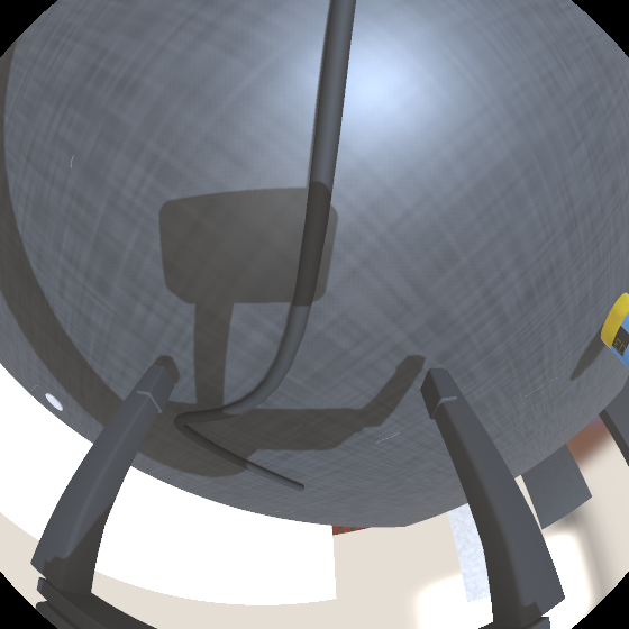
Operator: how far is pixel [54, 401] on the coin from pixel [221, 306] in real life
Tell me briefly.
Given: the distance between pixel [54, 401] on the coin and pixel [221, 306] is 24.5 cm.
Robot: 24.5 cm
